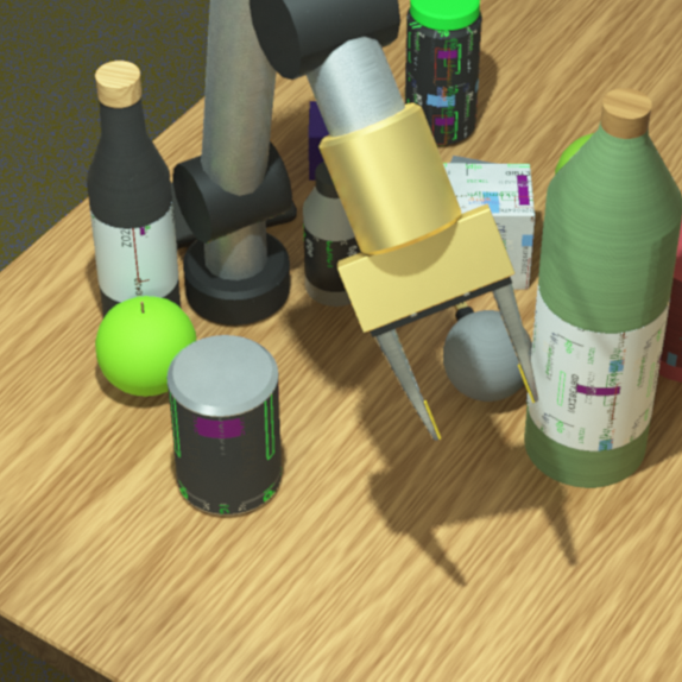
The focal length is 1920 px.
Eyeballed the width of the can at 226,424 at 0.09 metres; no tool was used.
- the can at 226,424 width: 0.07 metres.
